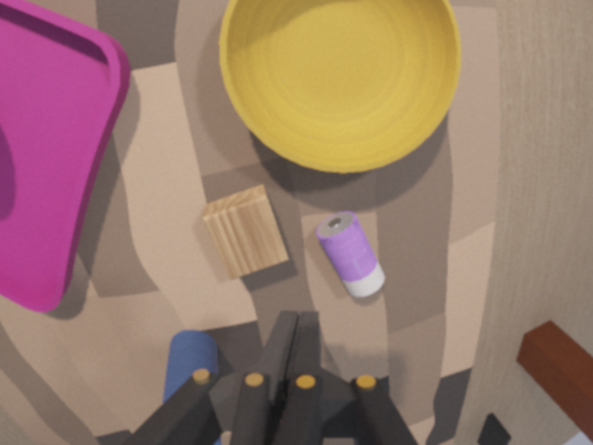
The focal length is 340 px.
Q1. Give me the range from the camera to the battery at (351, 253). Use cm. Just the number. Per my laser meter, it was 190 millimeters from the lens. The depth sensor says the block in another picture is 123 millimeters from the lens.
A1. 19

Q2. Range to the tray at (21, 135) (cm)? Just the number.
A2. 15

